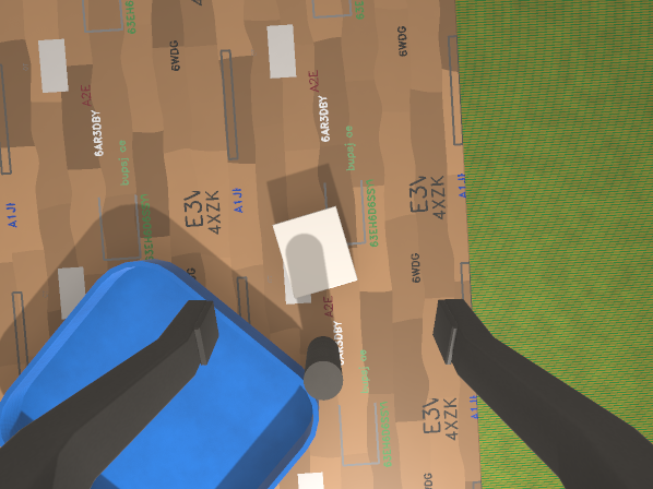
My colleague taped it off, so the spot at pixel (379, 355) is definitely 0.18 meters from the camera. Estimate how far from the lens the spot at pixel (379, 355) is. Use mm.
180

